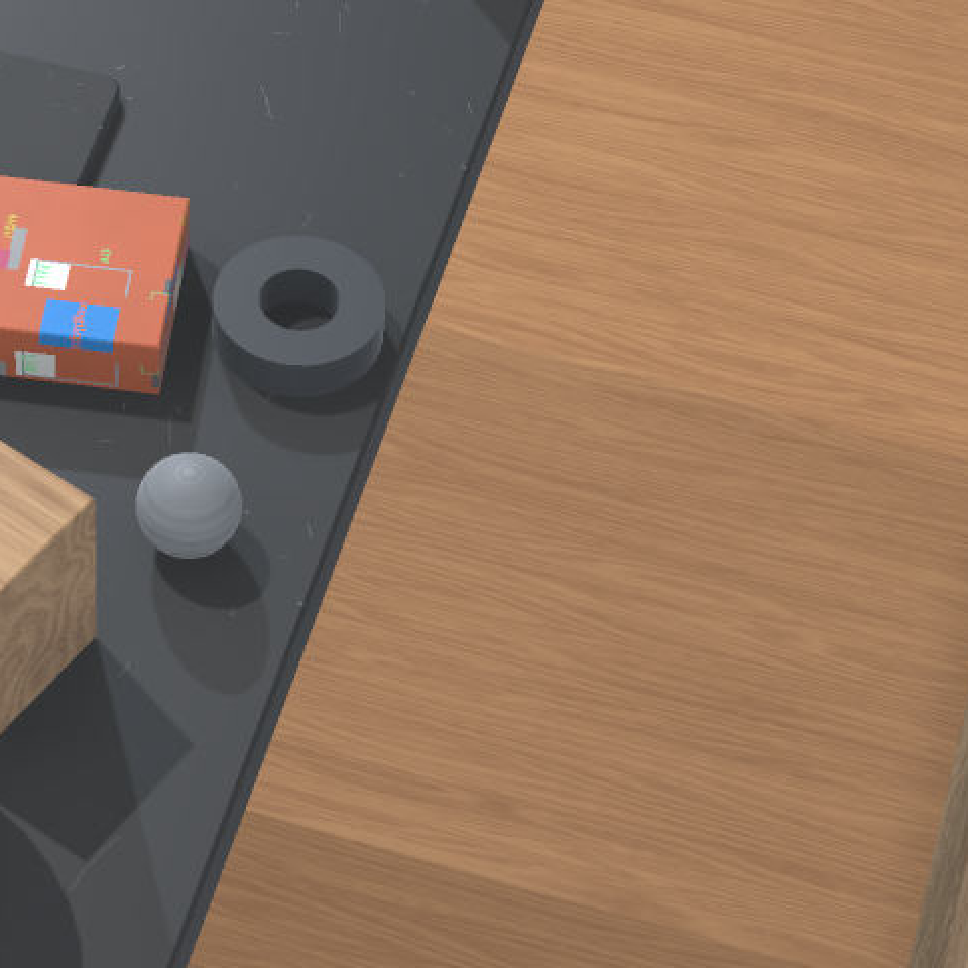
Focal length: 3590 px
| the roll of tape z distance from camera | 1.4 m |
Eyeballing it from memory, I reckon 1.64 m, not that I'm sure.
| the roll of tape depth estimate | 1.4 m |
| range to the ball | 1.33 m |
